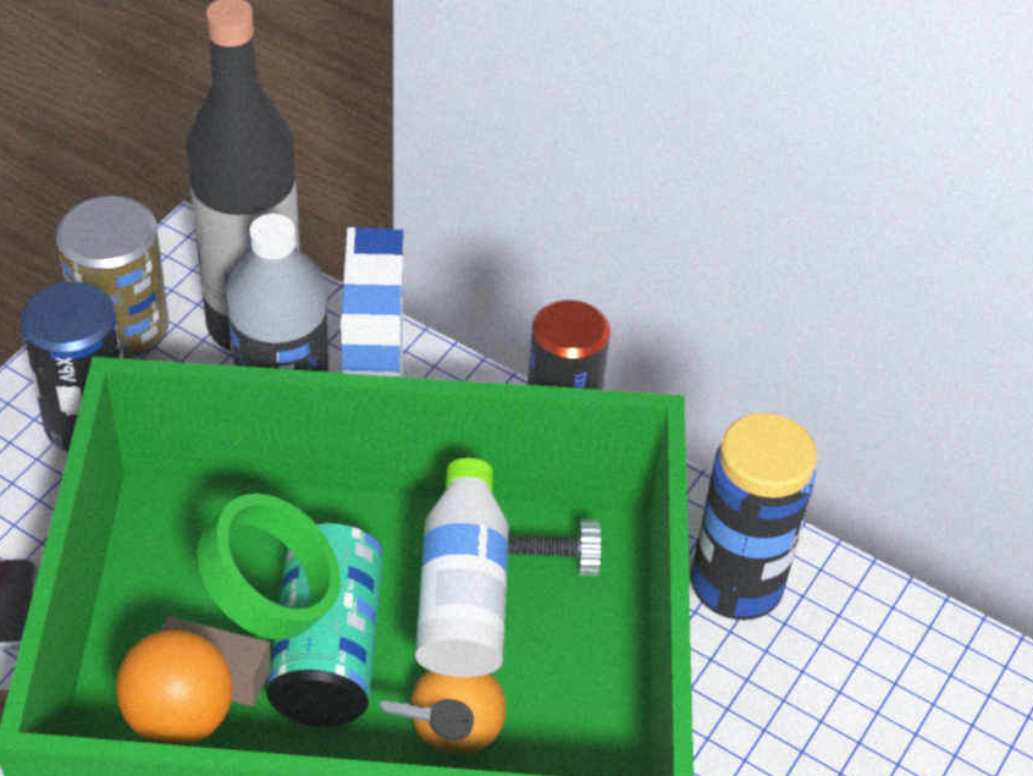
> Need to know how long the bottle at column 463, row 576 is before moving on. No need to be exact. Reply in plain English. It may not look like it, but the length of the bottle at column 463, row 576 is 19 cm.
The answer is 19 cm.
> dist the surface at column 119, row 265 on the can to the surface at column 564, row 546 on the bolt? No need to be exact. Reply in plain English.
51 cm
